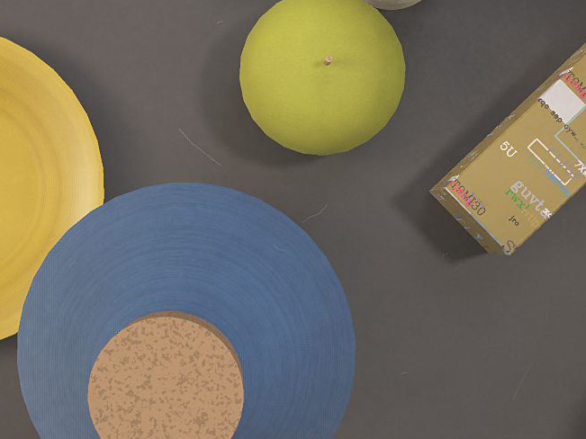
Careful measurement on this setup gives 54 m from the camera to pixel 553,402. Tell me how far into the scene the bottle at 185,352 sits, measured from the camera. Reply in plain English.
The depth is 22.4 centimetres.
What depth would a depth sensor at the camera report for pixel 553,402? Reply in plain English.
54 m can't be right. It looks like about 54.1 centimetres.
